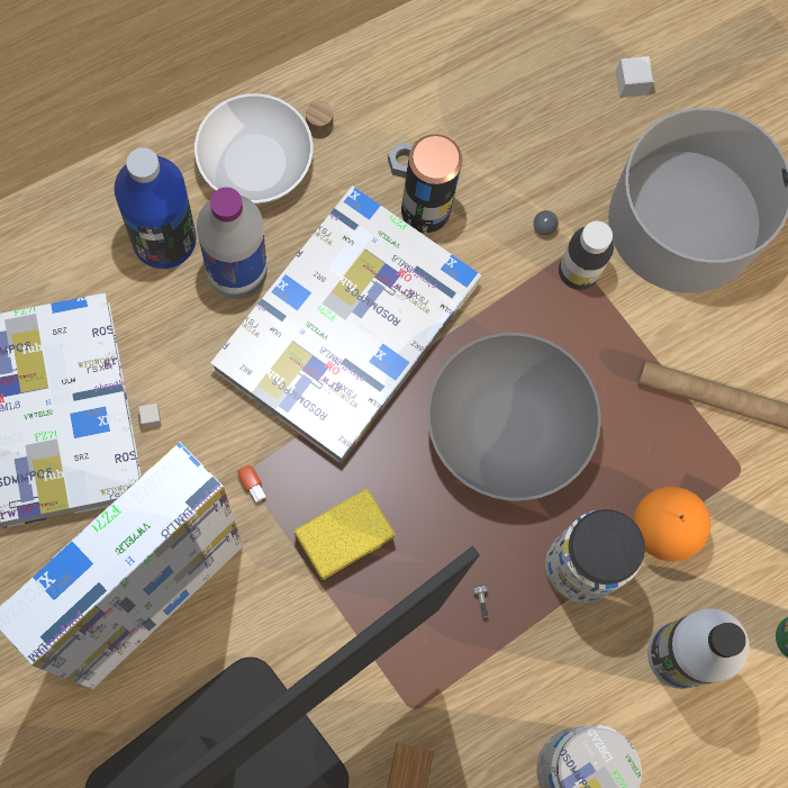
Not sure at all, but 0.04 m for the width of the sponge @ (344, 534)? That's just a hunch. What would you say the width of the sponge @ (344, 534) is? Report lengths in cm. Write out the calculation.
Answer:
Distance ~ 135.9 cm
Edge pixels: (330, 510), (359, 559)
Size in pixels = sqrt((359 - 330)**2 + (559 - 510)**2) = 57 px
Focal length ~ 1360 px
Actual size = distance * size in pixels / focal length = 135.9 * 57 / 1360 = 5.7 cm
